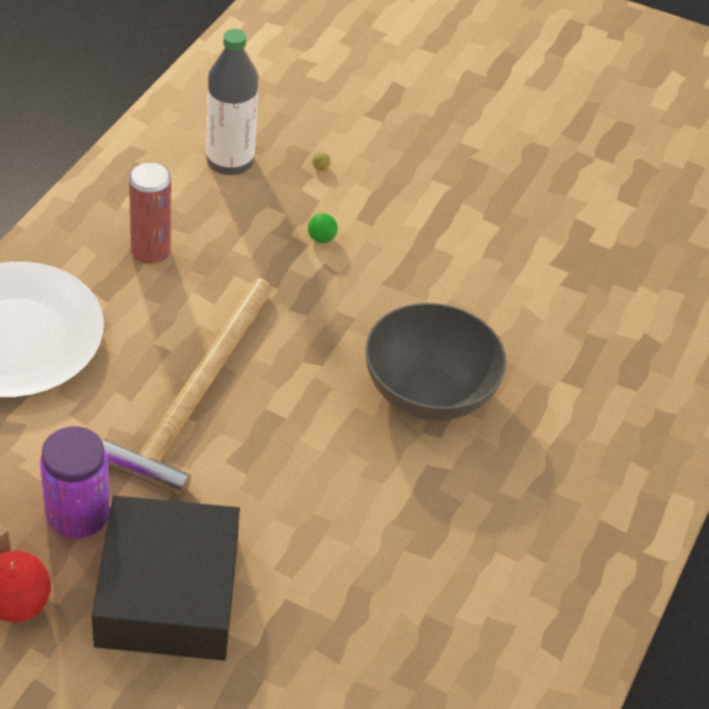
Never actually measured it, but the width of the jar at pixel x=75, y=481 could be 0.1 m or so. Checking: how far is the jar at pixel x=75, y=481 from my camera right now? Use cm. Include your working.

True size: about 7.1 cm
Opposite edges: (42, 484), (108, 480)
Apparent size = sqrt((108 - 42)^2 + (484 - 480)^2) = 66 px
Focal length: about 1500 px
Depth = focal length * true size / apparent size = 1500 * 7.1 / 66 = 161.4 cm
